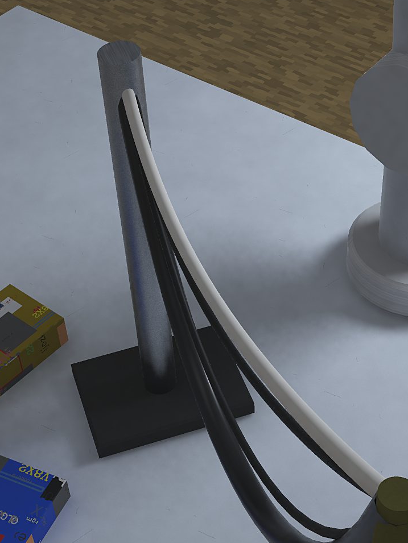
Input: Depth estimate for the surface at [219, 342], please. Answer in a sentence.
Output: The surface at [219, 342] has a depth from the camera of 81.8 centimetres.
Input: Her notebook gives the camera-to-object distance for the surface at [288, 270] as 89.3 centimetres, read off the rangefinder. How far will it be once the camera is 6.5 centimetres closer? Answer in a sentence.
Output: That would be 82.8 centimetres.
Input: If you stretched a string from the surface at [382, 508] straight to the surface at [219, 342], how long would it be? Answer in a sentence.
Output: A string stretched from the surface at [382, 508] to the surface at [219, 342] would measure 50.5 centimetres.
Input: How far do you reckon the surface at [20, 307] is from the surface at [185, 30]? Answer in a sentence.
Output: Taking depth into account, the surface at [20, 307] and the surface at [185, 30] are 212.2 centimetres apart.
